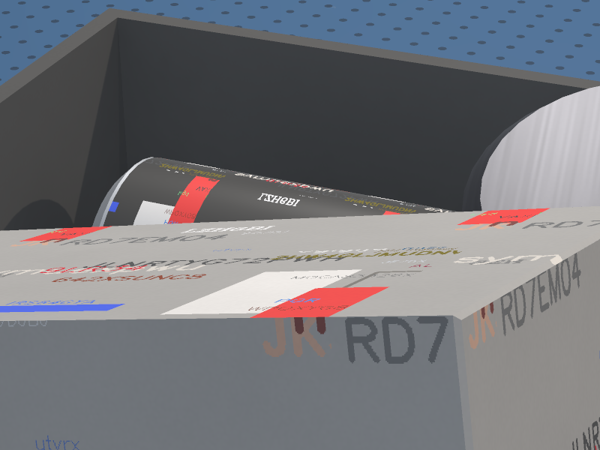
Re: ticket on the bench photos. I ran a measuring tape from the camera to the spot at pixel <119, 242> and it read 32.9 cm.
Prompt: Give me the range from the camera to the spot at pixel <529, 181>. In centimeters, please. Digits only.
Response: 36.9

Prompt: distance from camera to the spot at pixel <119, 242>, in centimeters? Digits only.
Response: 32.9

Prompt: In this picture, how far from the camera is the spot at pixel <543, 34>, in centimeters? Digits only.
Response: 66.8

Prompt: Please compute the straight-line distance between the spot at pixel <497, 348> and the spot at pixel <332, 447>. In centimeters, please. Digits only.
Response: 2.6

